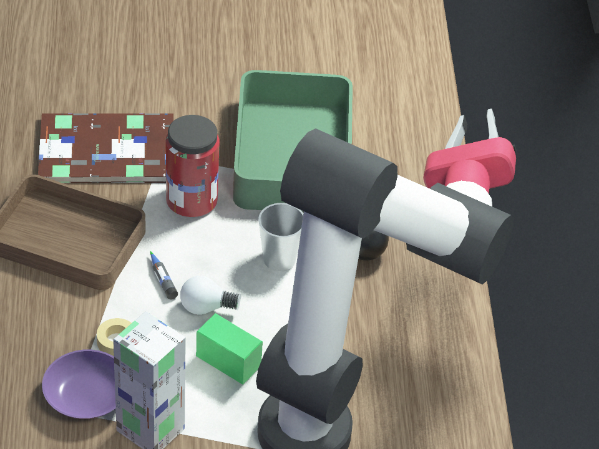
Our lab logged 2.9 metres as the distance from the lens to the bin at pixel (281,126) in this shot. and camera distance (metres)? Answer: 2.9 metres.
